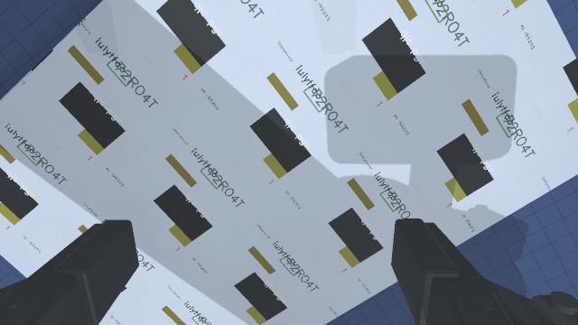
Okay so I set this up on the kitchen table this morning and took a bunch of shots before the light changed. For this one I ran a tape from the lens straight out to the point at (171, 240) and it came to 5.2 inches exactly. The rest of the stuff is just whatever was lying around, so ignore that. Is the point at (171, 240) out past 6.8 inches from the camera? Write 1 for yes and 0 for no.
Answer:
0
